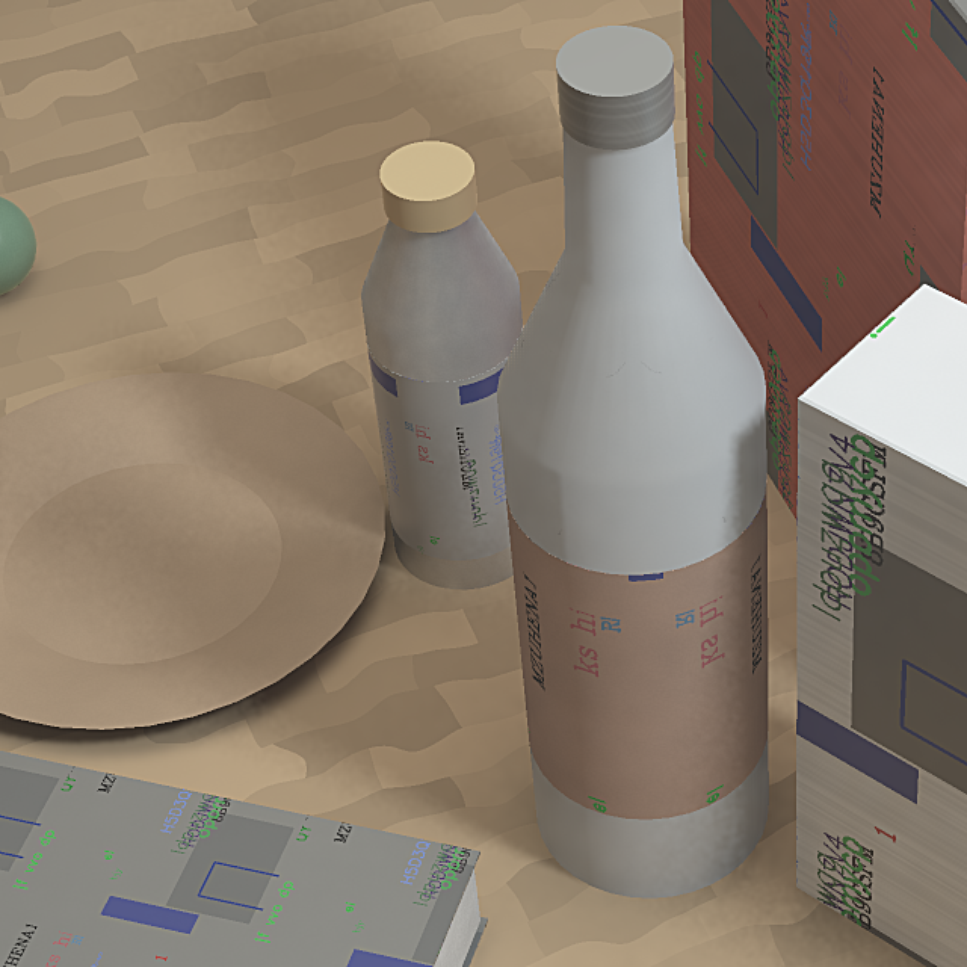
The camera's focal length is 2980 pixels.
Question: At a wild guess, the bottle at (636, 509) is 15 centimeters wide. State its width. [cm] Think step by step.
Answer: Distance ~ 83.9 cm
Edges: (503, 464), (764, 460)
Apparent size = sqrt((764 - 503)**2 + (464 - 460)**2) = 261 px
Actual size = distance * apparent size / focal length = 83.9 * 261 / 2980 = 7.3 cm
